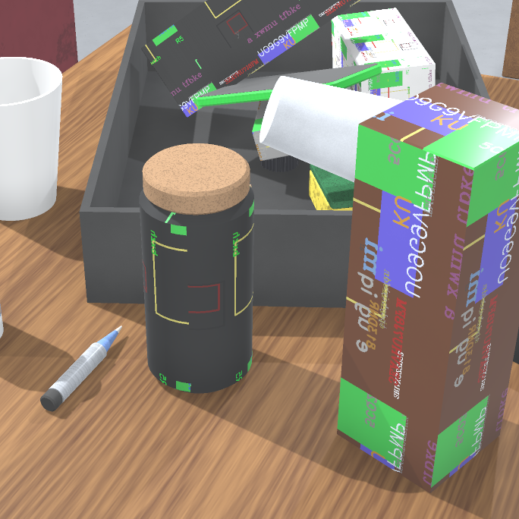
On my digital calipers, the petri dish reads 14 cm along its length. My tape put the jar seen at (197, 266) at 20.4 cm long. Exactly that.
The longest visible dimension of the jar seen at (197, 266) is 20.4 cm.
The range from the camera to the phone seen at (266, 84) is 118.1 cm.
